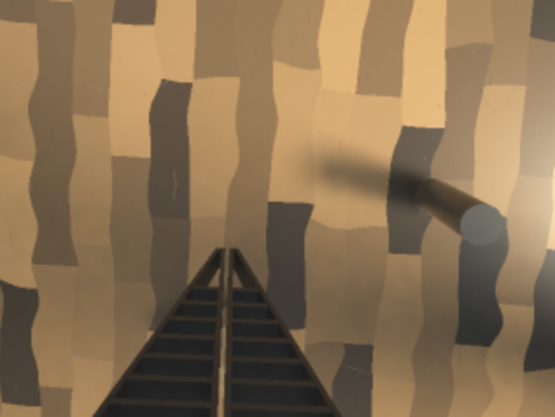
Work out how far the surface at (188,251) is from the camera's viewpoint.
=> 12.4 inches, roughly.
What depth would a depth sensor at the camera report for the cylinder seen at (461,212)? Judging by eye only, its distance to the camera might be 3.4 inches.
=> Estimated at 10.1 inches.
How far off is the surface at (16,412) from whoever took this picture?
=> I'd estimate 13.2 inches.
